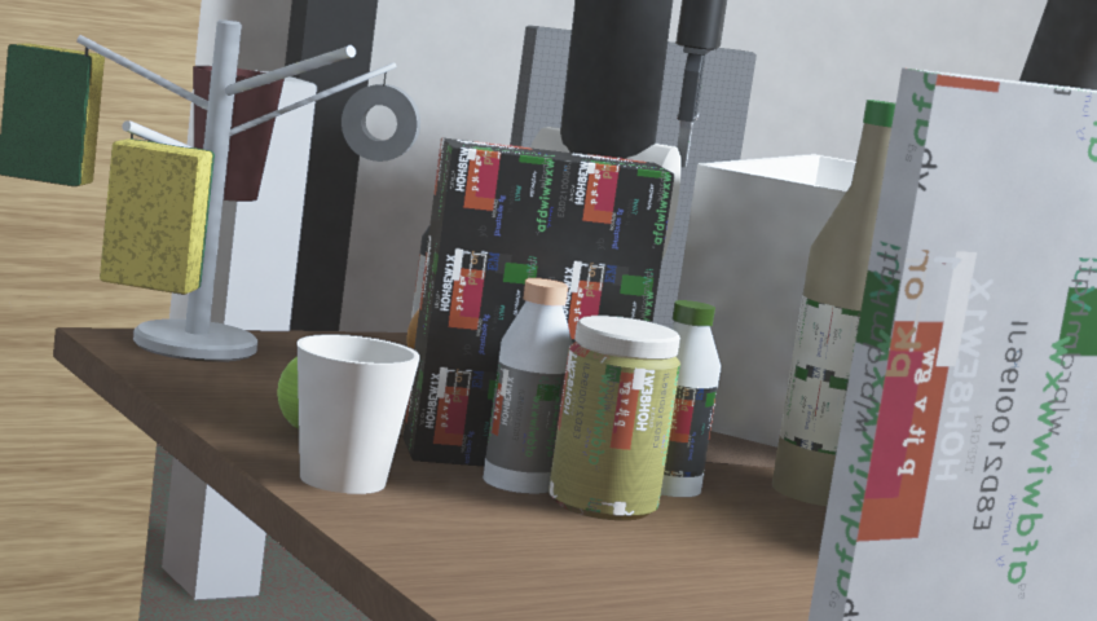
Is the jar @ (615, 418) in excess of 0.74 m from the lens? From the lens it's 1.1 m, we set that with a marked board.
Yes.
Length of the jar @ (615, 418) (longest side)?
0.12 m.
